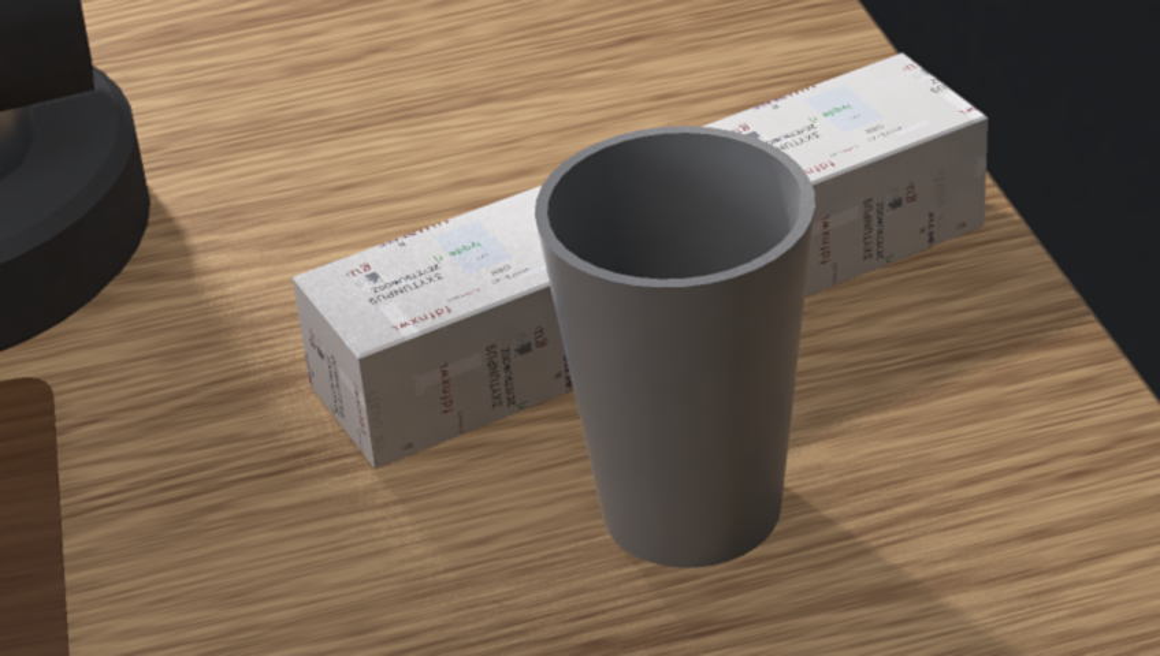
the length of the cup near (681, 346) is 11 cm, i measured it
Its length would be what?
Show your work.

True span = 11.0 cm (from the question)
There's nothing to calculate: the length is 11.0 cm.
